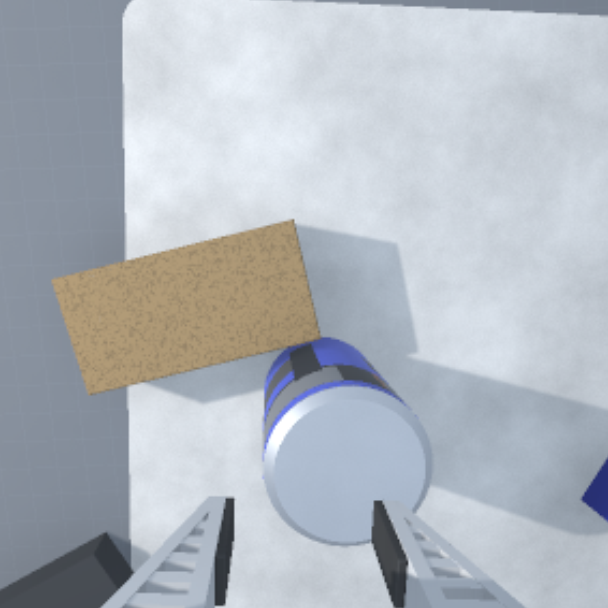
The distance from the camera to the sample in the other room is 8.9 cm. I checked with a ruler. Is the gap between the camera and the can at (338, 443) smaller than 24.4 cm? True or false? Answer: true
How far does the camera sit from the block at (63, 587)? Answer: The block at (63, 587) is at a depth of 30.3 cm.
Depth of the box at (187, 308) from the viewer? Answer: The box at (187, 308) sits 26.8 cm from the camera.
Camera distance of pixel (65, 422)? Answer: Pixel (65, 422) sits 32 cm from the camera.
